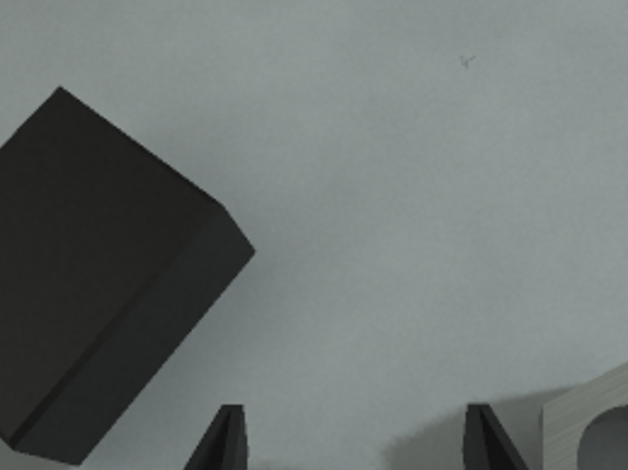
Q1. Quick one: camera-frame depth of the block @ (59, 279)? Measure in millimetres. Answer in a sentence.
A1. The depth is 135 mm.

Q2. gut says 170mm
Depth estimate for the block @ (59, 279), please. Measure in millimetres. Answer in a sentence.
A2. The camera is 135 mm from the block @ (59, 279).

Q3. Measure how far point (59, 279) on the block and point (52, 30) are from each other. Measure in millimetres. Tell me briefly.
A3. Looks like 73 mm.

